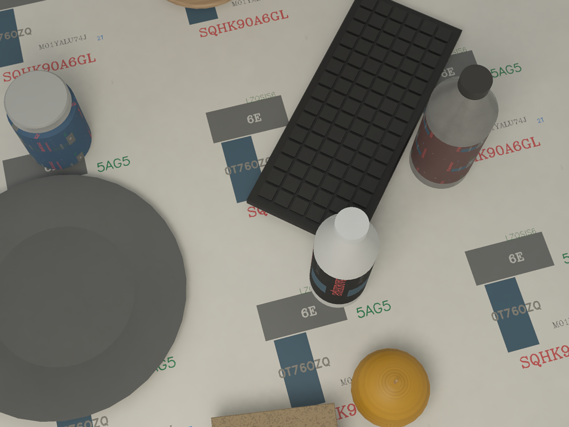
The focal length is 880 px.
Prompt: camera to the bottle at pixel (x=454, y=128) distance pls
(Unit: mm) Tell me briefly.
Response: Approximately 838 millimetres.

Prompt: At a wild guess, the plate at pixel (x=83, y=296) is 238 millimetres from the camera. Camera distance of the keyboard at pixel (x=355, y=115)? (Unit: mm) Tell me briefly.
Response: I'd say 983 millimetres.

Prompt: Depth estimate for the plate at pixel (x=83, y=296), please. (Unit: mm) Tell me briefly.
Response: Somewhere near 919 millimetres.

